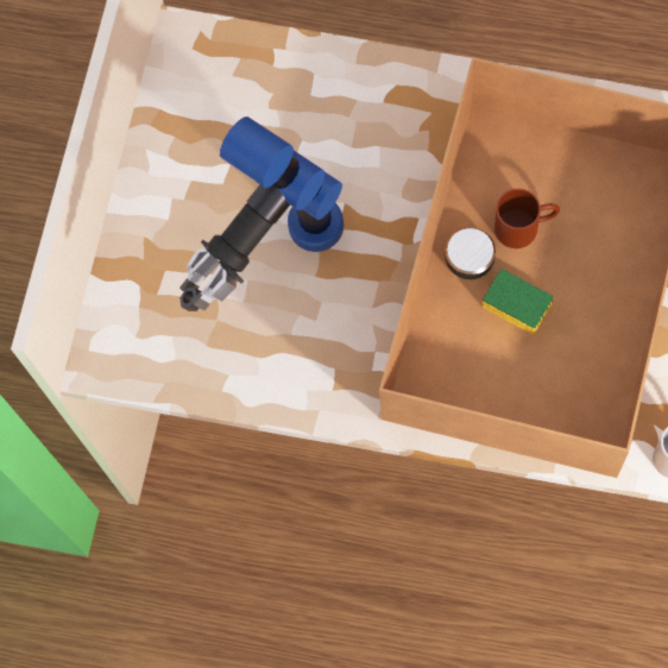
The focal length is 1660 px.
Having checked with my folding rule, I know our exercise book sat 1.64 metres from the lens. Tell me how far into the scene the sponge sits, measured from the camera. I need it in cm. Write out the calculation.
Actual size ≈ 7.3 cm
Opposite edges: (507, 320), (527, 283)
Size in pixels = √((527 - 507)² + (320 - 283)²) = 42 px
Distance = focal length × actual size / size in pixels = 1660 × 7.3 / 42 = 288.5 cm
